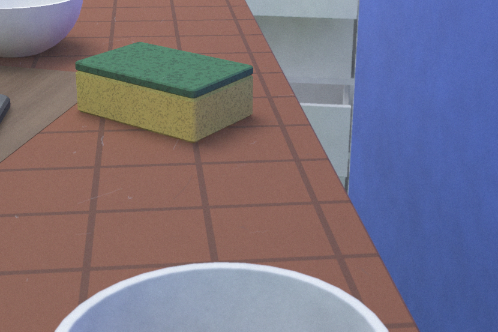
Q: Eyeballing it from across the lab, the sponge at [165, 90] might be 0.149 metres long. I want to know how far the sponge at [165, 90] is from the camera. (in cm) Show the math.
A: True size ≈ 12.2 cm
Edges: (76, 73), (252, 110)
Apparent size = √((252 - 76)² + (110 - 73)²) = 180 px
Focal length ≈ 870 px
Distance from the camera = focal length · true size / apparent size = 870 · 12.2 / 180 = 59.0 cm
